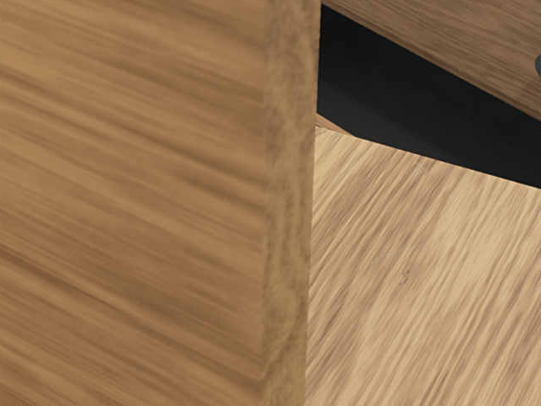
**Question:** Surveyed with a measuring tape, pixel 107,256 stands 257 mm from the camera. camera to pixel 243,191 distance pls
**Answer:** approx. 224 mm

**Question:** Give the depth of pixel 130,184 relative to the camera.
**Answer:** approx. 241 mm

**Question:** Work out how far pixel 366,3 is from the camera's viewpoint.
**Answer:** approx. 1516 mm

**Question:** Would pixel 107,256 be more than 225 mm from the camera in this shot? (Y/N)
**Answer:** Y

